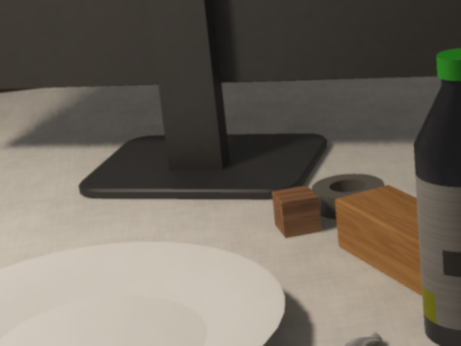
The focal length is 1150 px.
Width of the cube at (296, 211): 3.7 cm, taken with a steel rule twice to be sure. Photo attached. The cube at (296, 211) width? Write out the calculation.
True size ≈ 3.7 cm, as given
There's nothing to calculate: the width is 3.7 cm.
